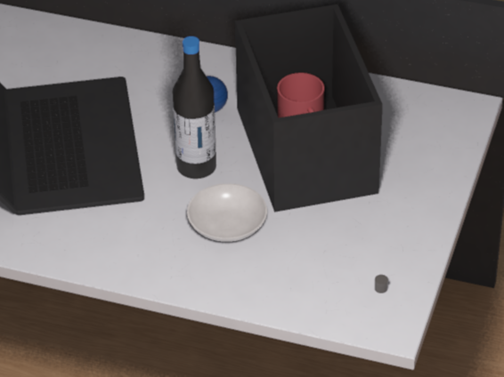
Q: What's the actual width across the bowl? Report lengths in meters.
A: I'd put it at 0.14 m.
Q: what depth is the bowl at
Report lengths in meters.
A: Estimated at 3.53 m.
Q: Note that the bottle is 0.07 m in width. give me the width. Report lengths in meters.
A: 0.07 m
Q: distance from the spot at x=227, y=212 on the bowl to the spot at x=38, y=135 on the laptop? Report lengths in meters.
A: Straight line: 0.4 m.
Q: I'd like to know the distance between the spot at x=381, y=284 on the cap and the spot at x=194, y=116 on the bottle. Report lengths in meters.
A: Straight line: 0.44 m.
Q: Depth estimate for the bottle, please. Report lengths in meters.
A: It's 3.35 m away.
